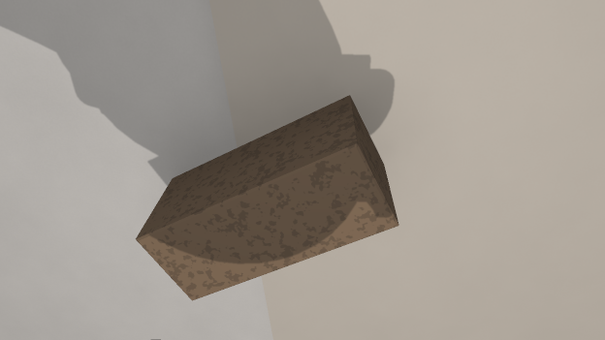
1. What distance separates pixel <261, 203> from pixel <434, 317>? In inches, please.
6
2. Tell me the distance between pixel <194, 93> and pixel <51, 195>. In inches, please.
3.9
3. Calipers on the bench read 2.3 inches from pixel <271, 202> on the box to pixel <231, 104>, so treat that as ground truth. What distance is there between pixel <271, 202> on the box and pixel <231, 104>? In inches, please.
2.3
